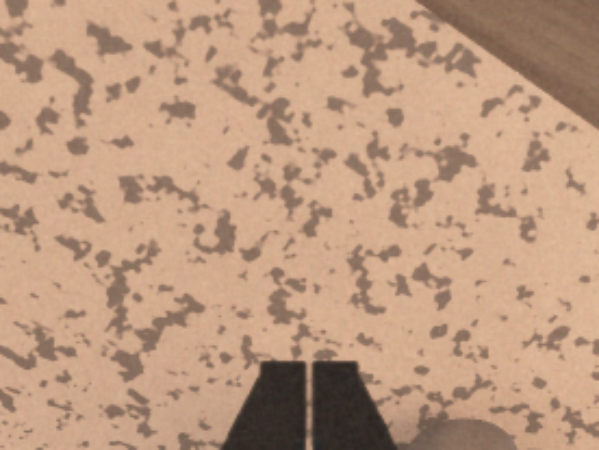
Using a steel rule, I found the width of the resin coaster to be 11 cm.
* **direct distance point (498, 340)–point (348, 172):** 9.6 cm
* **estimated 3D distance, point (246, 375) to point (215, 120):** 11 cm
